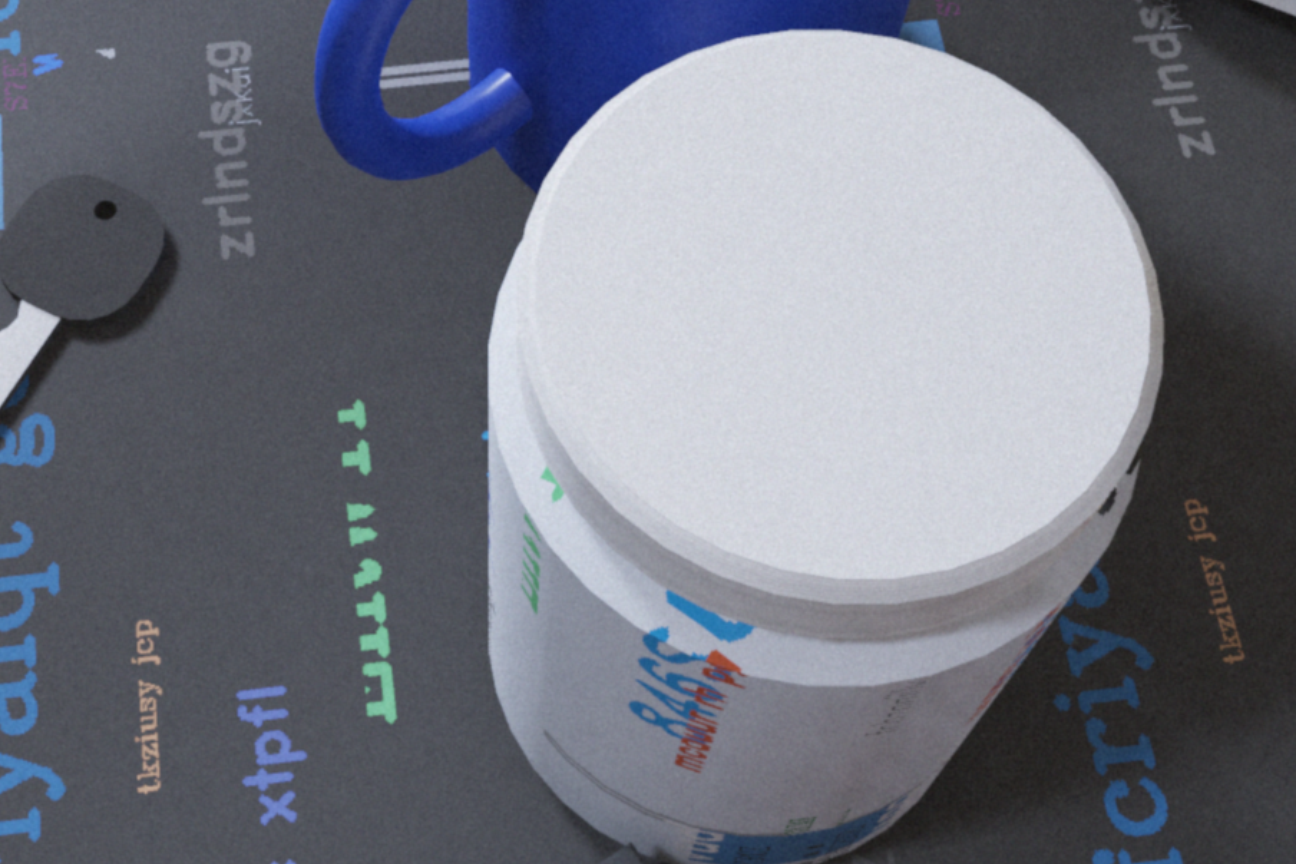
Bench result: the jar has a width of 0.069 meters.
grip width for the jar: 0.069 meters
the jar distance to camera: 0.209 meters
